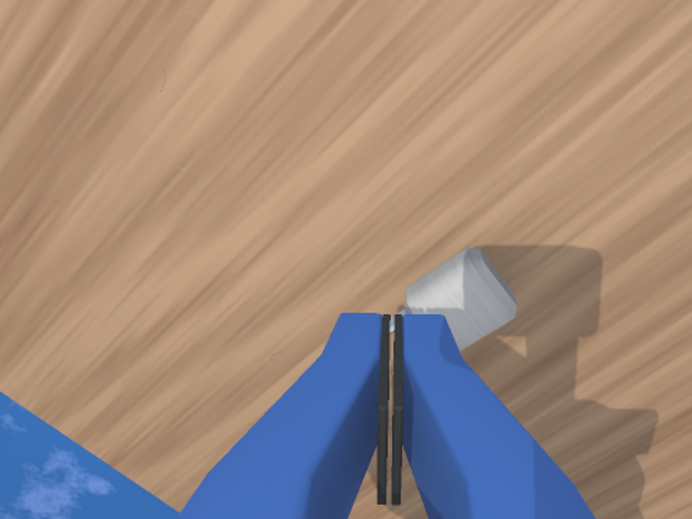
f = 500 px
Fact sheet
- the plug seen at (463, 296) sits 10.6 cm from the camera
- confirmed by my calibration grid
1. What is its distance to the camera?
10.6 cm.
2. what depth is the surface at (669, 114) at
9.8 cm.
